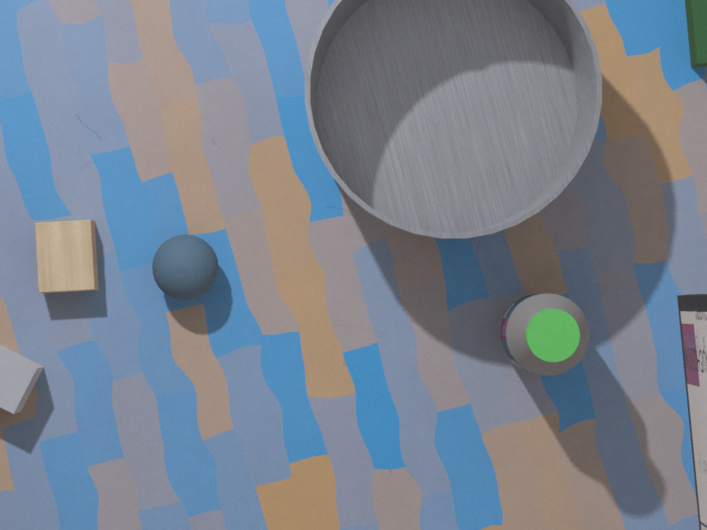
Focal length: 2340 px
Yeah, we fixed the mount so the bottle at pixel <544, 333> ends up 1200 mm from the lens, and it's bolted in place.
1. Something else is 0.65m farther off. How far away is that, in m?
1.85m
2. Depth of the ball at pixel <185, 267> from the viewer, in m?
Approx. 1.26m
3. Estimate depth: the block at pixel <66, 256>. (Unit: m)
Approx. 1.28m
